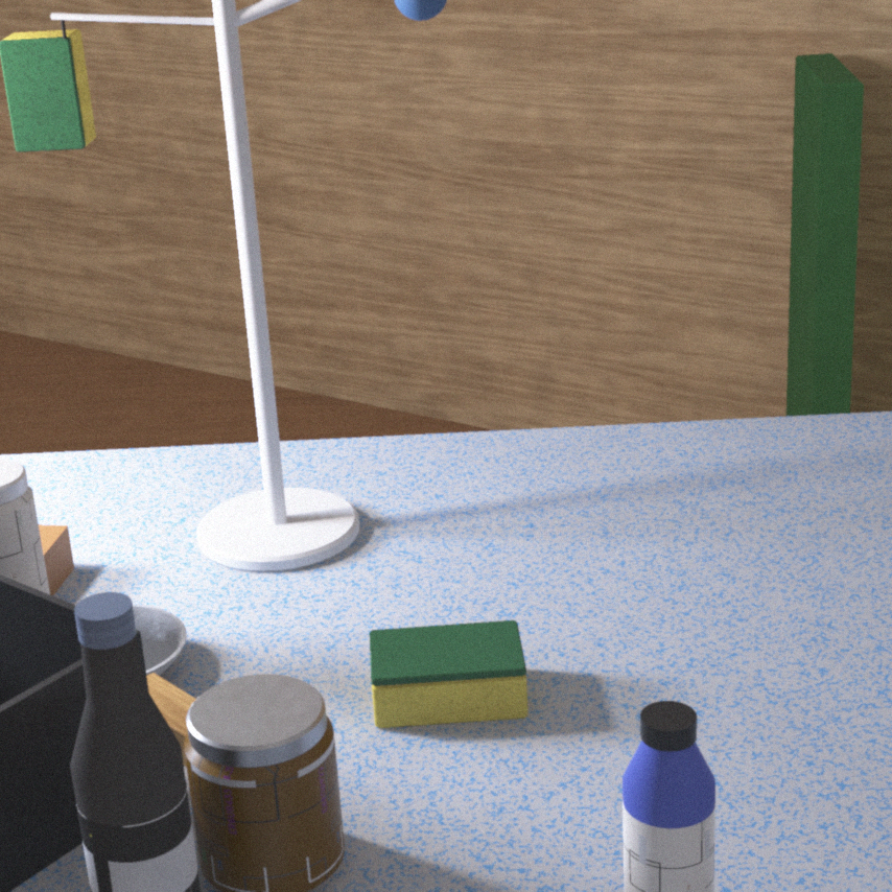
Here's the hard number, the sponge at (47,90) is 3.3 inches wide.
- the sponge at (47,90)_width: 3.3 inches
